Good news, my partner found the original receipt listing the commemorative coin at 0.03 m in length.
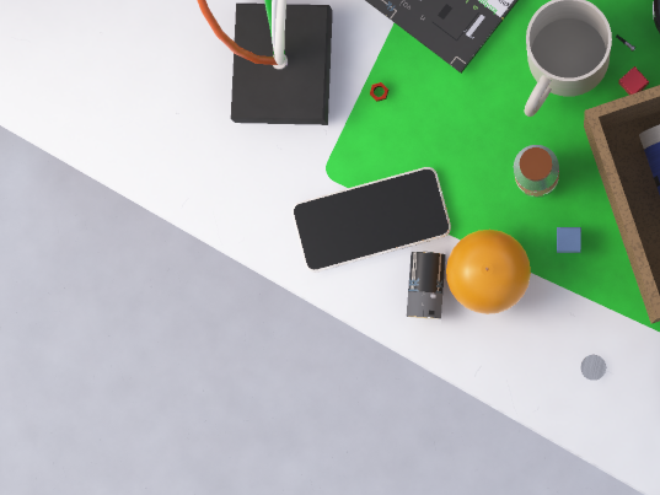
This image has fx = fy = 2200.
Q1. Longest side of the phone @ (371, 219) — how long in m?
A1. 0.14

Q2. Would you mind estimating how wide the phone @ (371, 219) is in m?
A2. 0.07

